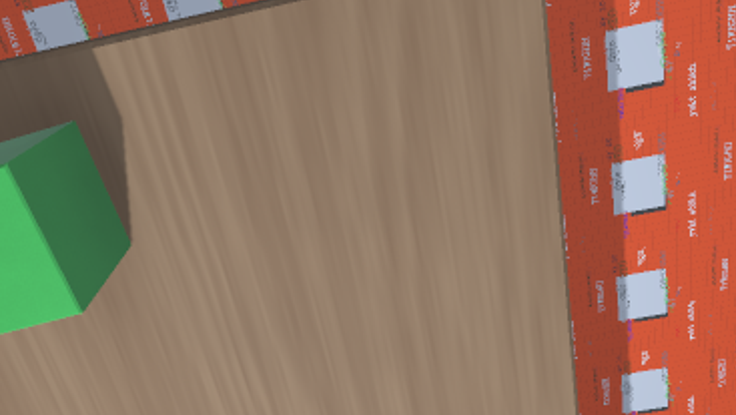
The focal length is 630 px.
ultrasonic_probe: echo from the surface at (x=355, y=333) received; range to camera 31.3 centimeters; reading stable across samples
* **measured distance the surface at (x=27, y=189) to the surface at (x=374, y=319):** 16.8 centimeters
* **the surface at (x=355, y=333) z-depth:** 31.3 centimeters
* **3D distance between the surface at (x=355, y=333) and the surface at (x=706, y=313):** 131.2 centimeters
